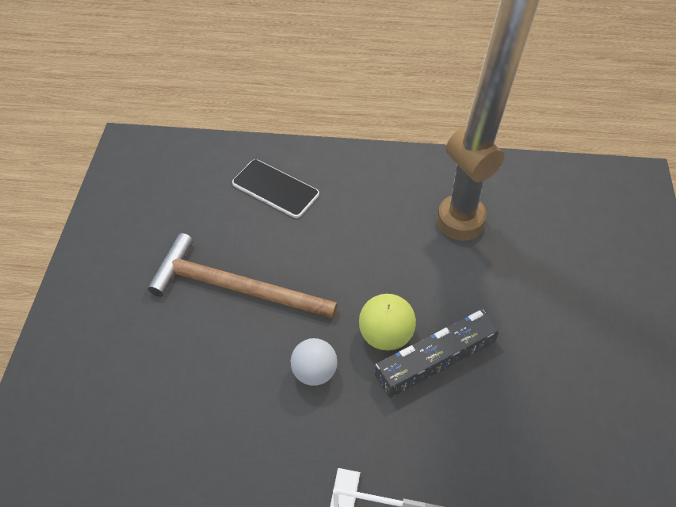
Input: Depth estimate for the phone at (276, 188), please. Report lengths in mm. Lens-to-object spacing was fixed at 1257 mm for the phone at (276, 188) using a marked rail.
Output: The camera is 1257 mm from the phone at (276, 188).
